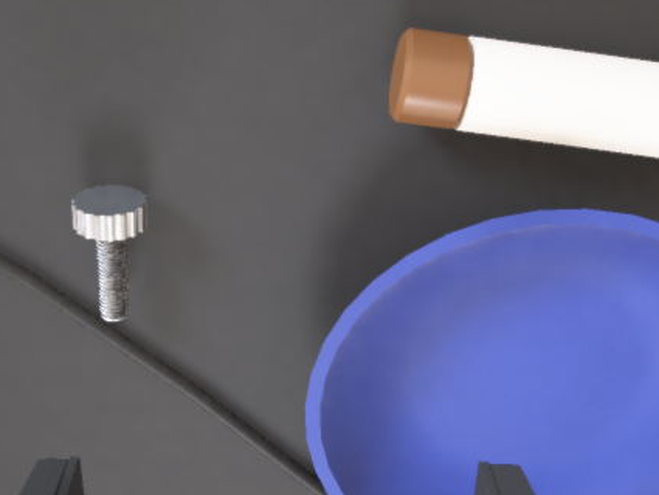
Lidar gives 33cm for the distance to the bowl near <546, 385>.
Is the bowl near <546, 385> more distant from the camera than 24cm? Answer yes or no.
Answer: Yes.
